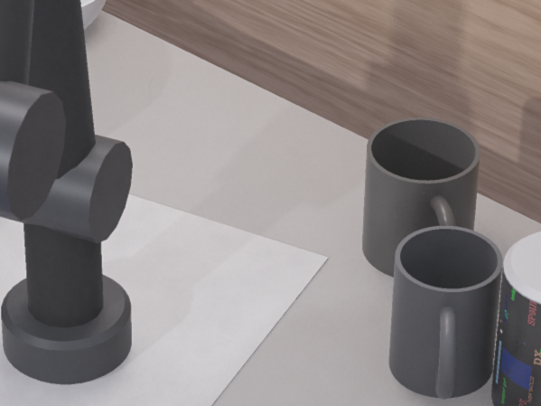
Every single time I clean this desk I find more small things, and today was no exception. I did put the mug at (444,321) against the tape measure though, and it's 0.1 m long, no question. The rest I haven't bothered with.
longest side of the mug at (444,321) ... 0.1 m
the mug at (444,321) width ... 0.06 m
